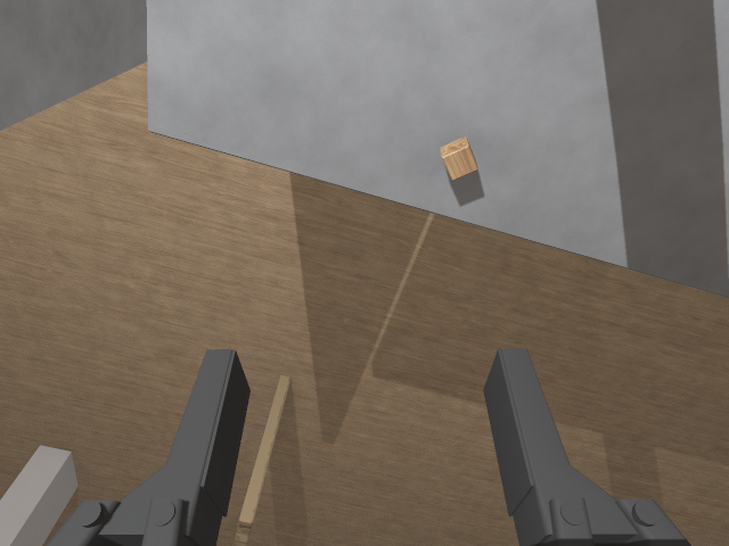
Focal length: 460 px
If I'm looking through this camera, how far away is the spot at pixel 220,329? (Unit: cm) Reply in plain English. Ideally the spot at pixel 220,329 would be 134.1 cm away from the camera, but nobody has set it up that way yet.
The z-distance from the camera to the spot at pixel 220,329 is 179.8 cm.
